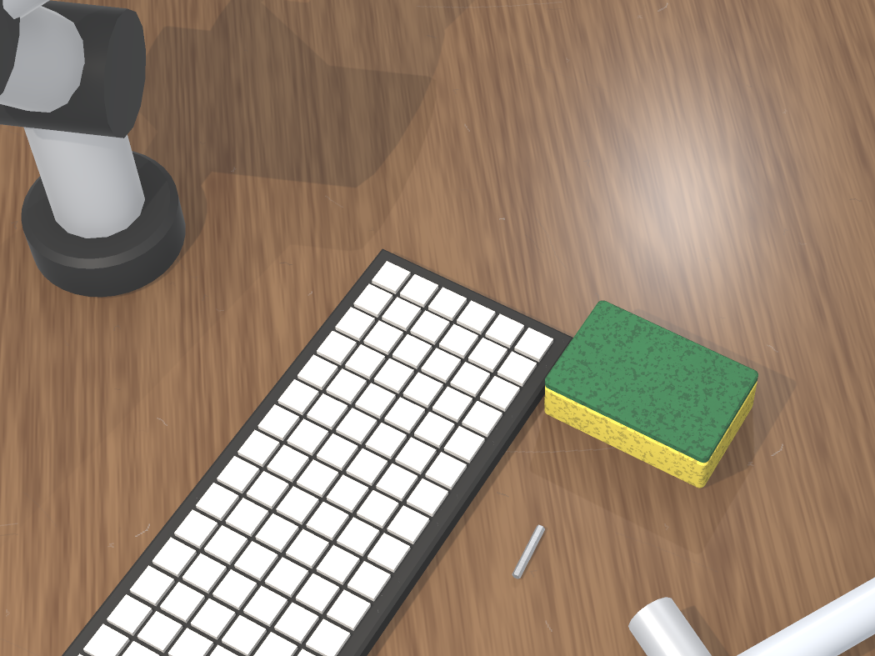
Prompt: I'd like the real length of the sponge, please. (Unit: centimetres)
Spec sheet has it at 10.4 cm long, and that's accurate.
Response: It's 10.4 centimetres long.

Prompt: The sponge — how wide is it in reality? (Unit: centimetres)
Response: 7.1 centimetres wide.

